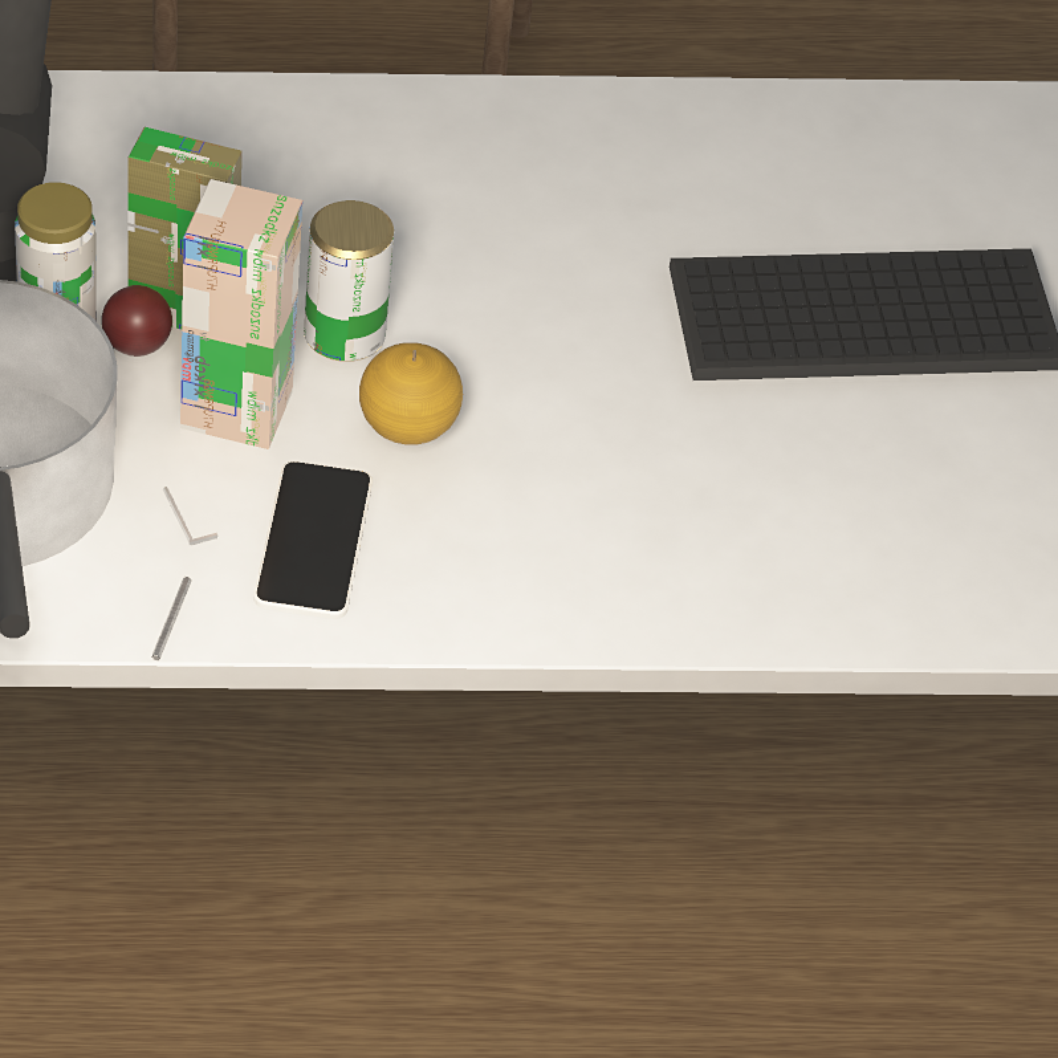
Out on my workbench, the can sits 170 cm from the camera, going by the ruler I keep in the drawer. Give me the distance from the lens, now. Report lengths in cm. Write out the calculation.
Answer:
Distance ≈ 170.0 cm (from the question)
Answer: 170.0 cm
